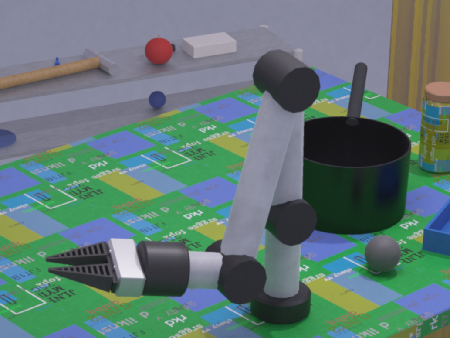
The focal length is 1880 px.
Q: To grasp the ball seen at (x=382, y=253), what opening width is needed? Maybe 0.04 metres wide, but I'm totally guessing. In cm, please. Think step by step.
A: Depth ≈ 277.1 cm
Edges: (369, 240), (395, 266)
Apparent size = sqrt((395 - 369)^2 + (266 - 240)^2) = 37 px
Real size = depth * apparent size / focal length = 277.1 * 37 / 1880 = 5.5 cm
